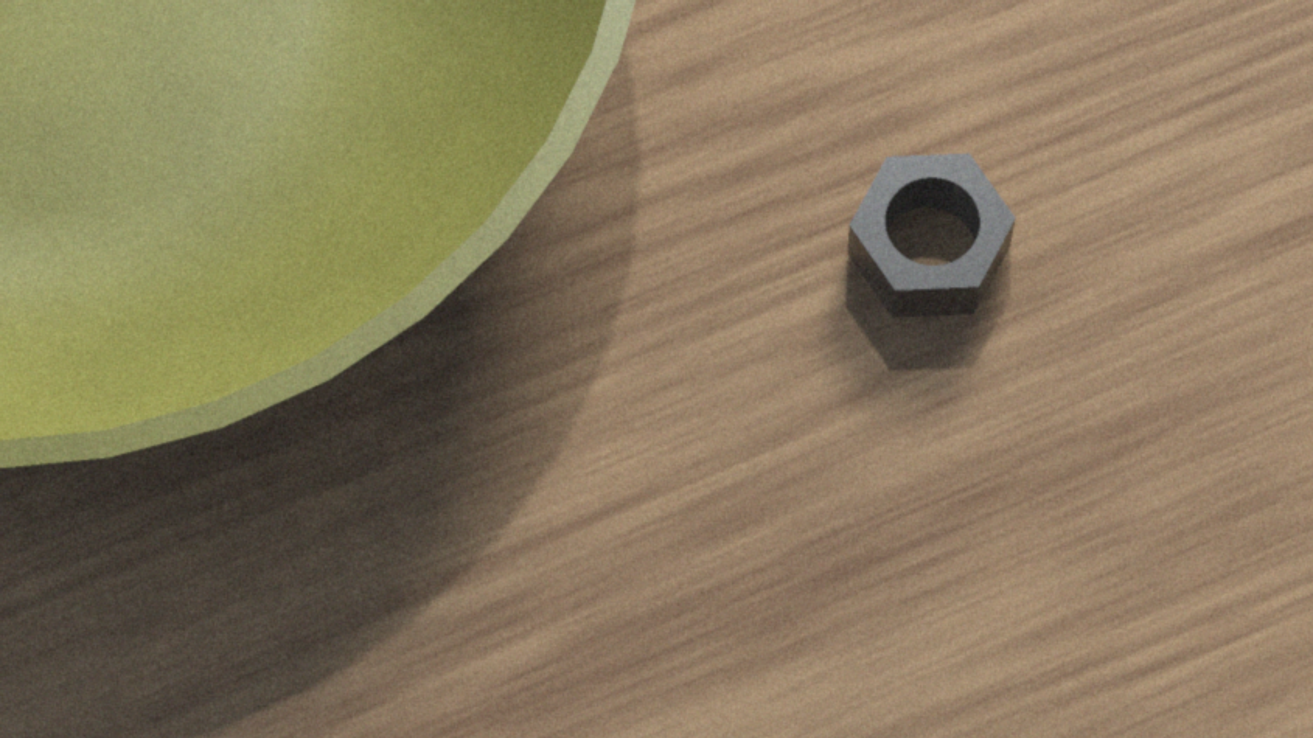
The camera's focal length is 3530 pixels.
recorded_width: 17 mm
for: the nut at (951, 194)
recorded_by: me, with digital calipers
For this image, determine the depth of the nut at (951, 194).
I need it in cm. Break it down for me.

Physical size = 1.7 cm (as stated)
Opposite edges: (849, 235), (1012, 235)
Apparent size = 1012 - 849 = 163 px
Distance = focal length * physical size / apparent size = 3530 * 1.7 / 163 = 36.8 cm
